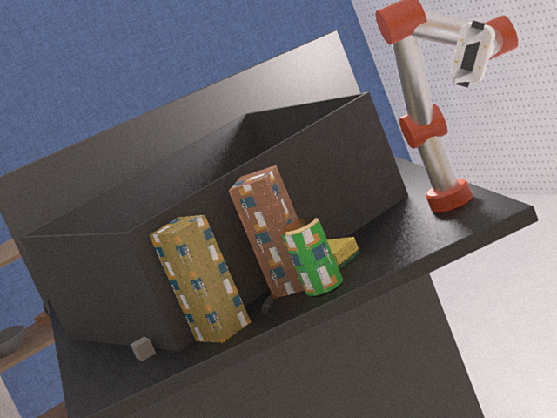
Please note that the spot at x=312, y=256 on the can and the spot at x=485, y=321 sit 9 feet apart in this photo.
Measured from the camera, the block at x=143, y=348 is 8 feet away.
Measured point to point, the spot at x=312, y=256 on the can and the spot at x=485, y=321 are 9 feet apart.
